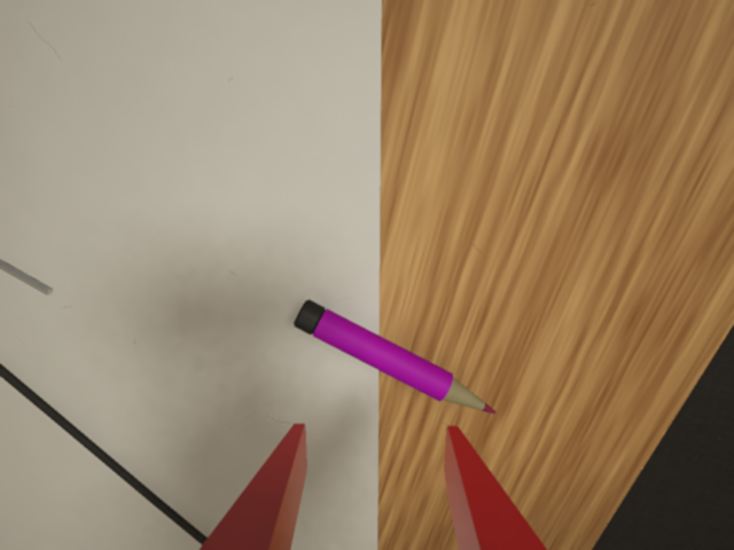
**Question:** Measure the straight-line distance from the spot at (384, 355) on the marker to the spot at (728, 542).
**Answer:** Approx. 151.3 cm

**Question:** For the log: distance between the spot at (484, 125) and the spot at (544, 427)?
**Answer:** Approx. 13.1 cm

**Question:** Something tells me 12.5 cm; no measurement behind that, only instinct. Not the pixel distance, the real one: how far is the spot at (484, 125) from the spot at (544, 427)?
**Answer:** Approx. 13.1 cm

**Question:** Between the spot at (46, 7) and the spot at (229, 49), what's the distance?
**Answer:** Approx. 7.1 cm

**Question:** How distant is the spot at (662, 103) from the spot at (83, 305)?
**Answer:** Approx. 24.8 cm

